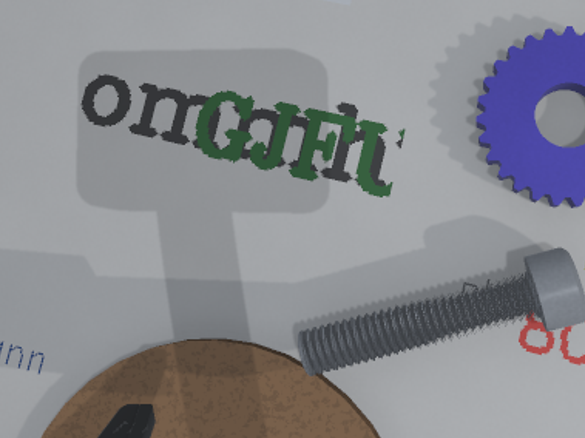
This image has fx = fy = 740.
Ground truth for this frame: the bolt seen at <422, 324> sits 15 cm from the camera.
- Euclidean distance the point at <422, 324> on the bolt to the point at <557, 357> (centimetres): 3.1
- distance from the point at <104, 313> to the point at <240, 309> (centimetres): 3.3
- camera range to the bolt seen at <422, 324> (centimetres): 15
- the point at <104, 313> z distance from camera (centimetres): 17.8
